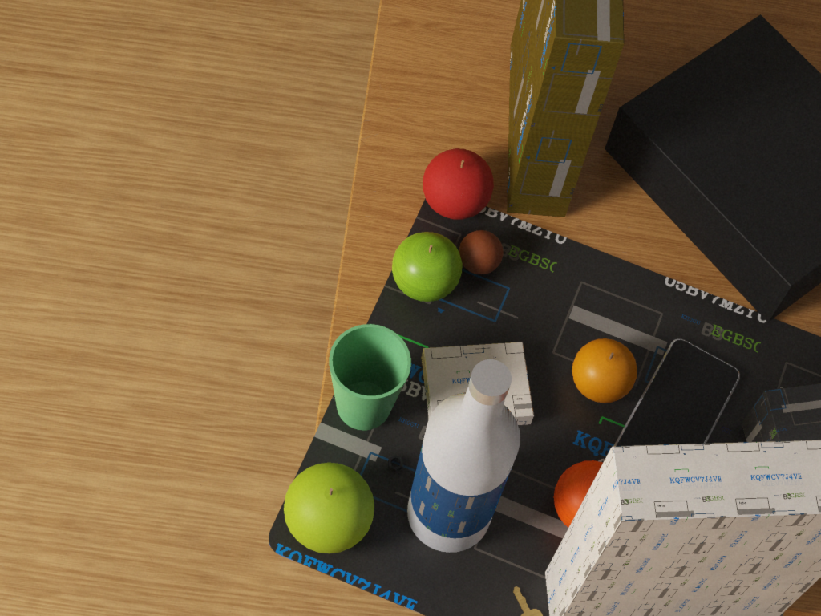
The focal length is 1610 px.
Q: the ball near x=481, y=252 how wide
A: Looks like 0.04m.
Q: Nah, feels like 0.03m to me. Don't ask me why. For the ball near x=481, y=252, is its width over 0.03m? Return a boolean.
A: True
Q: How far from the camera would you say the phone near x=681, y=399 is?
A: Roughly 1.52m.
